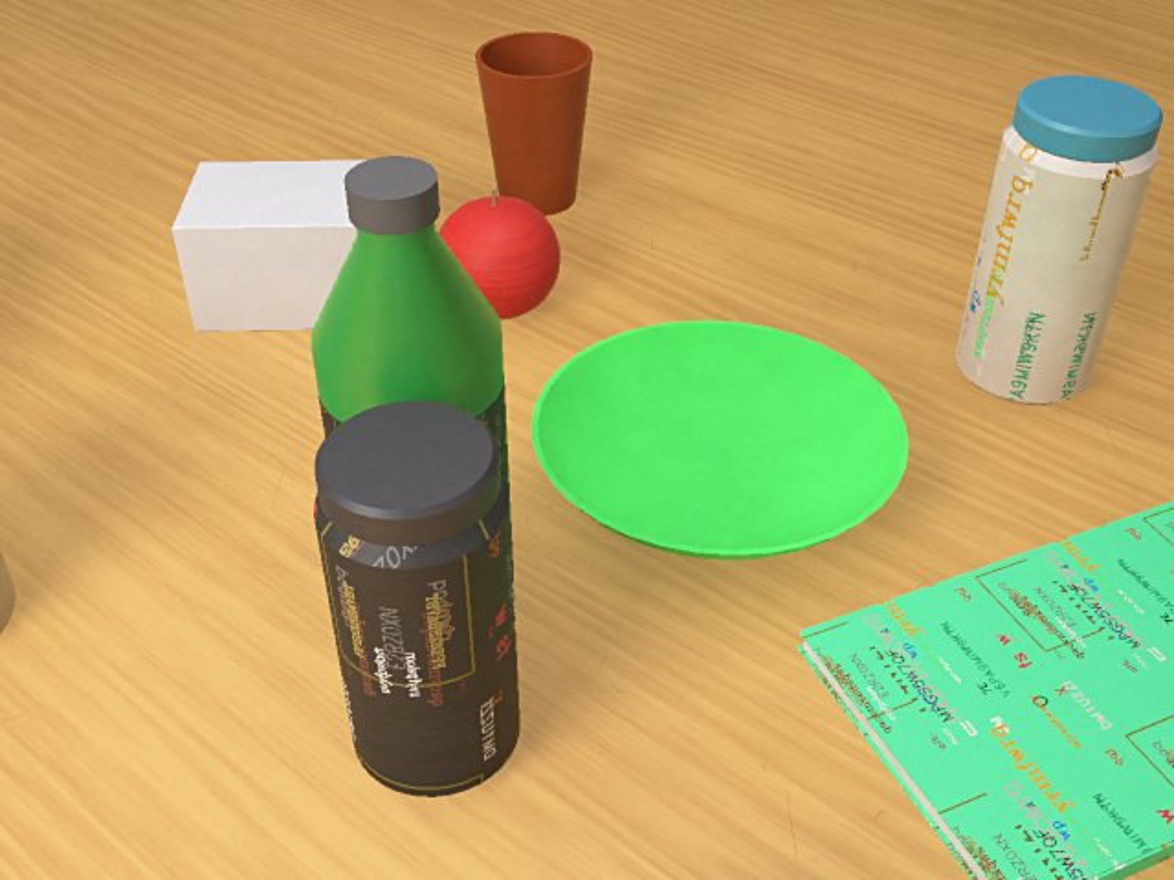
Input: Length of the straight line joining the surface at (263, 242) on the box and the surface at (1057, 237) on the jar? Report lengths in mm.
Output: 389 millimetres.
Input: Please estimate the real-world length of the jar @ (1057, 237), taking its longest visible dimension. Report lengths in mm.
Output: 157 millimetres.
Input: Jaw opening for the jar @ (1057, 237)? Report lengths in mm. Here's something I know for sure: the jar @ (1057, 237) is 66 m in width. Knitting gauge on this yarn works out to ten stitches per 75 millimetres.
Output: About 66 millimetres, going by the photo. Is 66 m a typo?
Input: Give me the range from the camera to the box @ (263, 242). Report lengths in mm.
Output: 676 millimetres.
